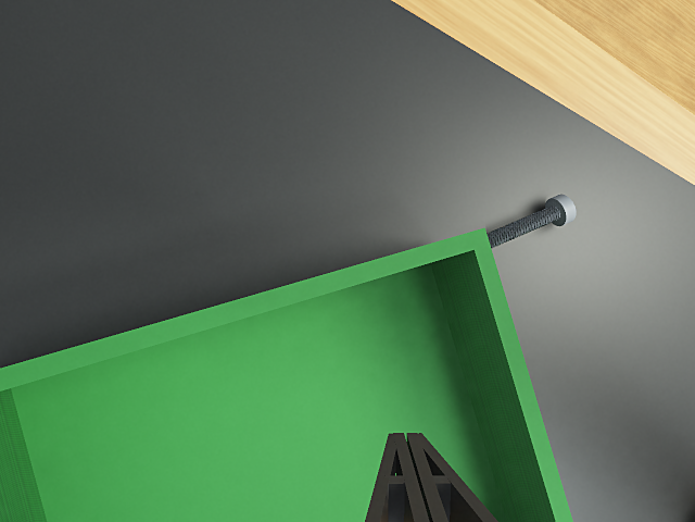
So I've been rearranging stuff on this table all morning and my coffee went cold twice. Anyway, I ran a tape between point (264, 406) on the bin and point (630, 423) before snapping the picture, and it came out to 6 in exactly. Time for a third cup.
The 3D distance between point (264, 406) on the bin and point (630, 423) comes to 6 in.
